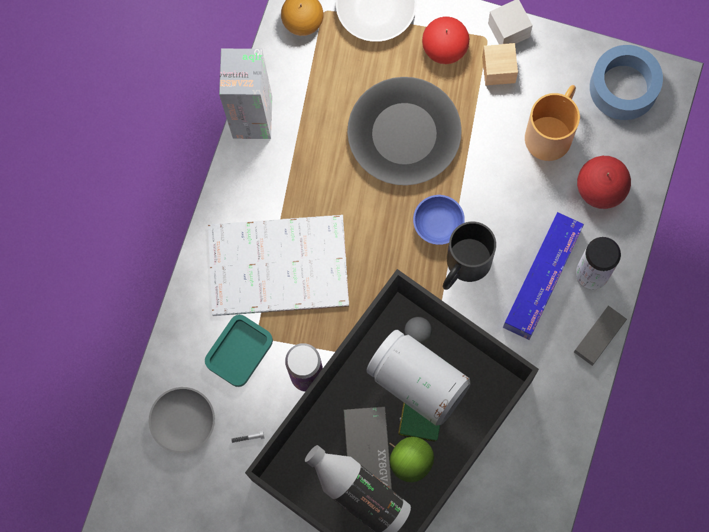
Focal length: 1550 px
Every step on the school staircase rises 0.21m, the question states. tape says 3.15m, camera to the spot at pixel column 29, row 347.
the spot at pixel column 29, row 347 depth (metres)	3.15
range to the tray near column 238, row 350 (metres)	2.44
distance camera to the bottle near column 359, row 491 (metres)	2.24
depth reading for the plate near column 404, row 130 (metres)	2.51
